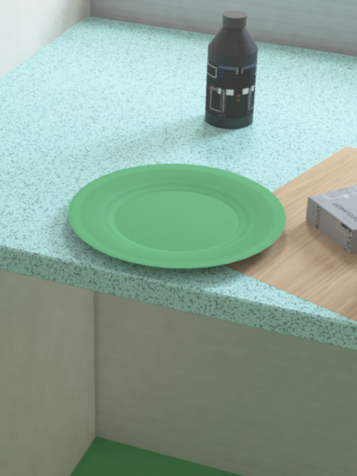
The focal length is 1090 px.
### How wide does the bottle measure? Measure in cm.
6.2 cm

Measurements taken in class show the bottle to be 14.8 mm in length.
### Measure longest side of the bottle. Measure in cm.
That 14.8 mm doesn't fit this picture. I'd estimate 14.8 cm.

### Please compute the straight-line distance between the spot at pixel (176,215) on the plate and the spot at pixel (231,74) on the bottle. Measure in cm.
25.8 cm

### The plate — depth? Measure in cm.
118.1 cm

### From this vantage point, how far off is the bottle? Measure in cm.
135.5 cm

